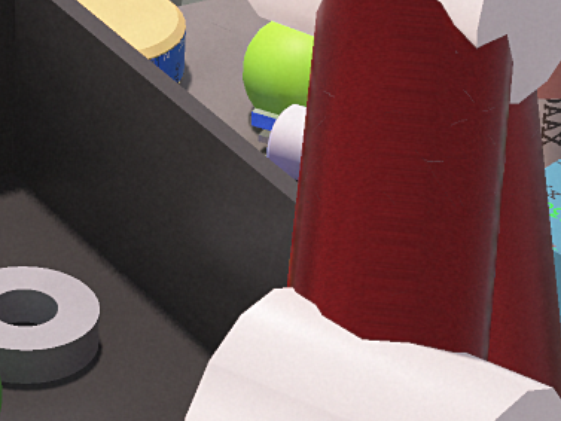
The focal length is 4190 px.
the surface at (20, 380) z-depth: 1.96 metres
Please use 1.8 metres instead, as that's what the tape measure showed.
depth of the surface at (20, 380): 1.8 metres
